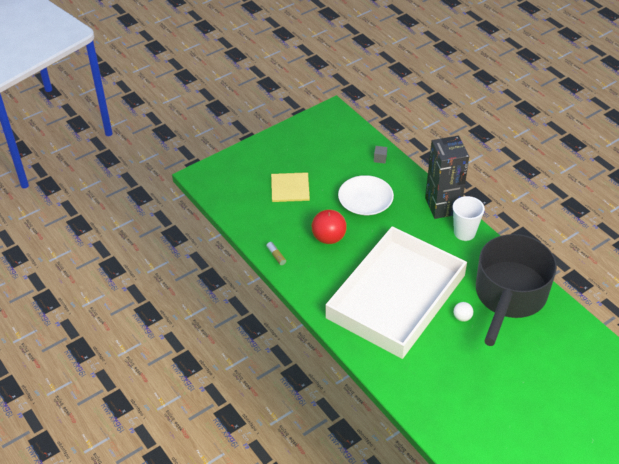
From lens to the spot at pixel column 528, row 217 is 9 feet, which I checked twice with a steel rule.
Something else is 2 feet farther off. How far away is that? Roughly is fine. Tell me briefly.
That would be 11 feet.
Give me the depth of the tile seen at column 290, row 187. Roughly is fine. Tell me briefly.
It's 7 feet away.
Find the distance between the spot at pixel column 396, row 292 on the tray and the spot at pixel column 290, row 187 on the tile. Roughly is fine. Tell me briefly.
I get 1 foot.
